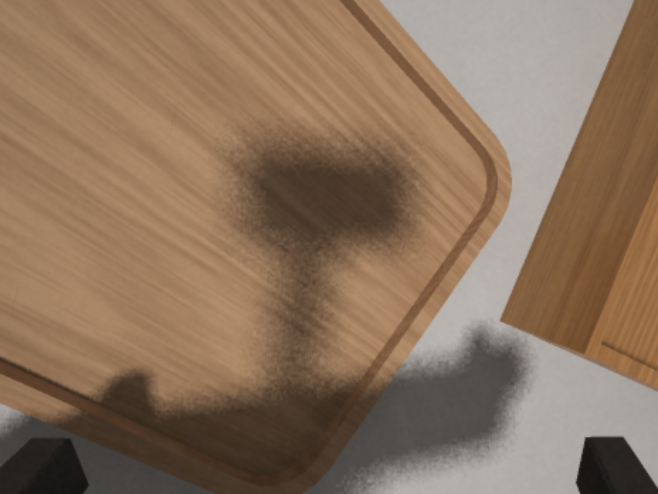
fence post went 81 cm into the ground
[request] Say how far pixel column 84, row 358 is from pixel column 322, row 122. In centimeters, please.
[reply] 9.9
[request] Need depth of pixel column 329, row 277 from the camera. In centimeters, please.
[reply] 17.2
